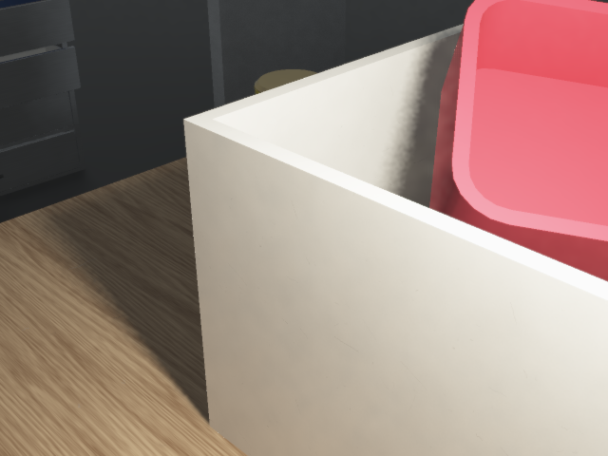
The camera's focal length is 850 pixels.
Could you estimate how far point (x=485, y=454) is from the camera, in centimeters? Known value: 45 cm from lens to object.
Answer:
The stated value is 45 centimeters.
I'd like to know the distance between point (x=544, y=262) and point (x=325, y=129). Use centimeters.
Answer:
I get 27 centimeters.
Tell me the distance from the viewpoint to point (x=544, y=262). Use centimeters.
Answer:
The camera is 38.8 centimeters from point (x=544, y=262).
